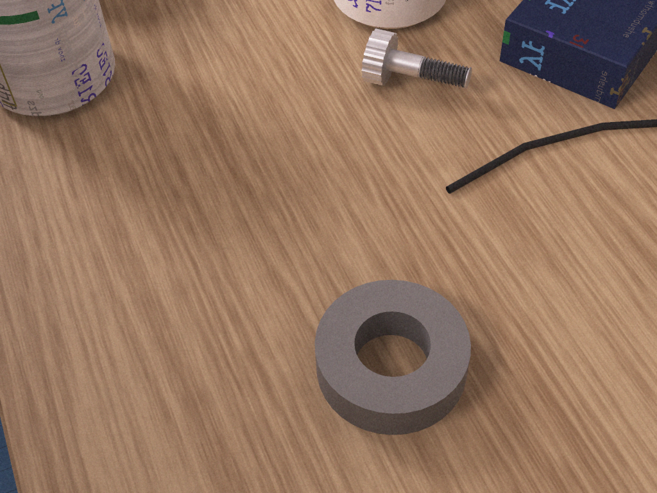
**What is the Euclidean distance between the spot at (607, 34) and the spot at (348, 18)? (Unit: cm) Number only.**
14.8

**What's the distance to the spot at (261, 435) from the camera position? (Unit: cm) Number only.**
39.8

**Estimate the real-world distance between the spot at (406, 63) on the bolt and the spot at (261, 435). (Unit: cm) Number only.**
21.7

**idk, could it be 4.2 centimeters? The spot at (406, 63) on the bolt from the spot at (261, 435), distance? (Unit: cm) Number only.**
21.7

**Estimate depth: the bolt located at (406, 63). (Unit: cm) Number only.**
50.6

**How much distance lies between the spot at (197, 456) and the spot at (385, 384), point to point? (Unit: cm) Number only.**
8.3

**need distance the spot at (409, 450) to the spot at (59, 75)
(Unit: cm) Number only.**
26.1

